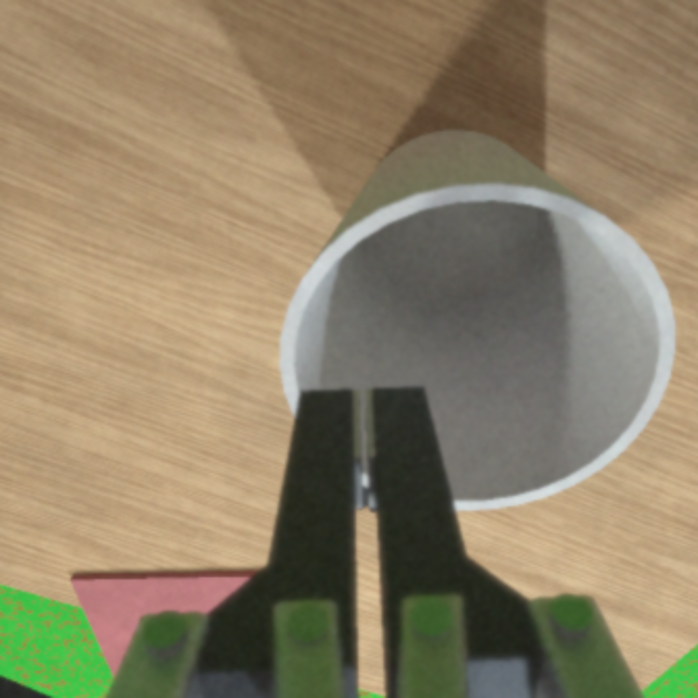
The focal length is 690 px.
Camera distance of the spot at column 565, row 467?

157 mm

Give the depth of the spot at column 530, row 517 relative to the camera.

271 mm

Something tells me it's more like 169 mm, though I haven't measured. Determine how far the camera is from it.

271 mm

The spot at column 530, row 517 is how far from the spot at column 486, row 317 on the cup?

104 mm

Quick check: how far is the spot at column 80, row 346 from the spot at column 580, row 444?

168 mm

